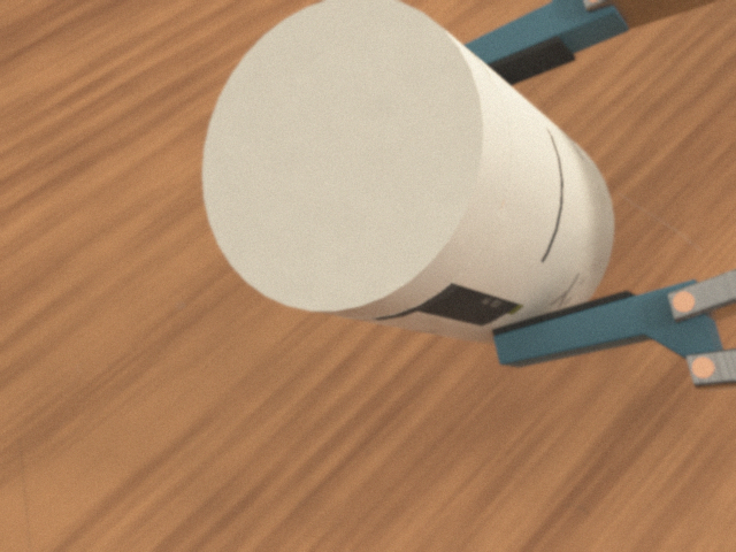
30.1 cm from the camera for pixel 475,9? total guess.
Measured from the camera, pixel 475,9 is 57.4 cm away.
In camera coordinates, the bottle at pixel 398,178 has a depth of 18.9 cm.
